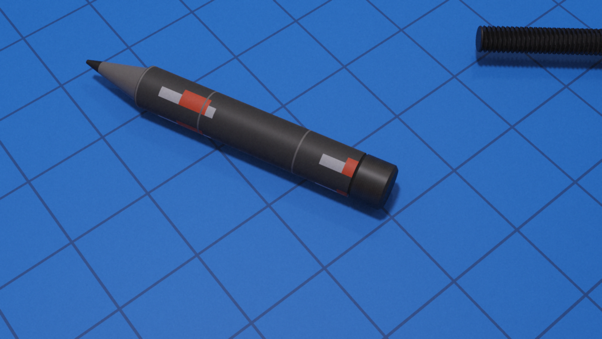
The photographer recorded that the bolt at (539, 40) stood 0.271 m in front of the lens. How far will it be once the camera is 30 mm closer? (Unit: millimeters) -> 241
